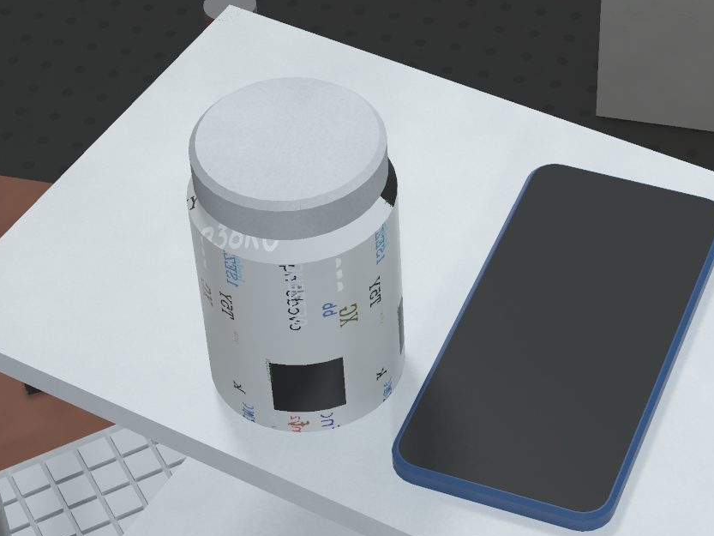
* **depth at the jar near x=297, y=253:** 23.3 inches.
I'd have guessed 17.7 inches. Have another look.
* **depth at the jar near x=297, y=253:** 23.3 inches.
